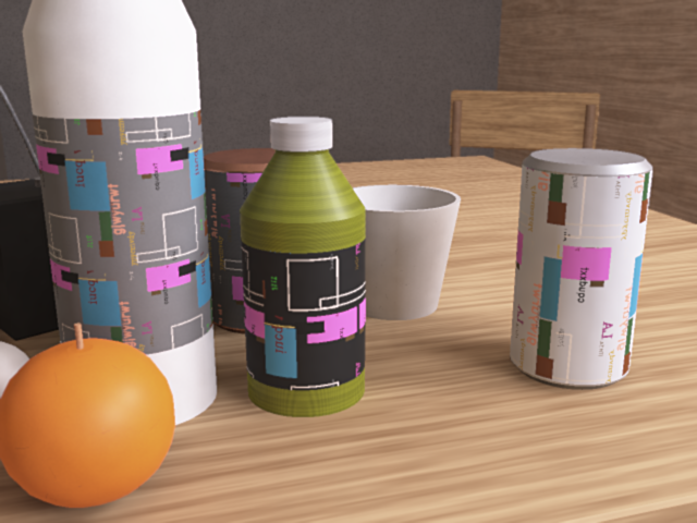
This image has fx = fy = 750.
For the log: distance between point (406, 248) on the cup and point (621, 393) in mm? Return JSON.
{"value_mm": 156}

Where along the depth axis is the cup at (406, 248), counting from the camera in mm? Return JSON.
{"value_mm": 481}

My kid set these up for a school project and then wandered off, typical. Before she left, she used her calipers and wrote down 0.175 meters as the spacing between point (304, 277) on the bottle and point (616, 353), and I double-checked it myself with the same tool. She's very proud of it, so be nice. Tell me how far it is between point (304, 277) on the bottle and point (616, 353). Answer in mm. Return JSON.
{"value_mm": 175}

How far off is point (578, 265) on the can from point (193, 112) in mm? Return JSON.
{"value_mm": 205}

